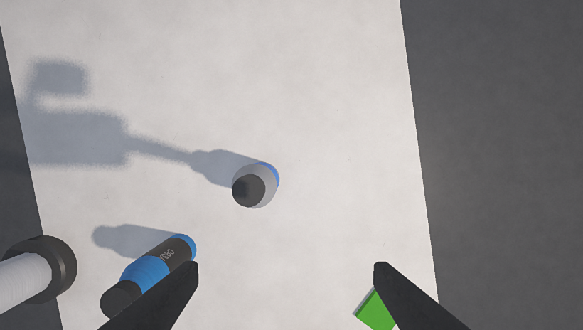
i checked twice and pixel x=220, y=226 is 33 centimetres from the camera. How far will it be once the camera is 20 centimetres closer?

That comes to 13 centimetres.

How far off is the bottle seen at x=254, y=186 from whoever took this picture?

Depth: 21.7 centimetres.

